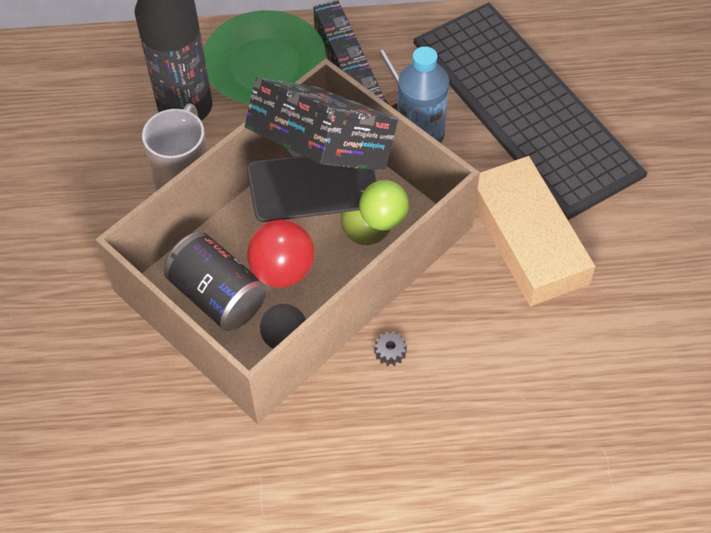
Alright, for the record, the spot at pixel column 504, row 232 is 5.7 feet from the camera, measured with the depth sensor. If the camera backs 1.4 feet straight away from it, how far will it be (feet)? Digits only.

7.1

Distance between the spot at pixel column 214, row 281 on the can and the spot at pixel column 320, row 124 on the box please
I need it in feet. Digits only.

0.9

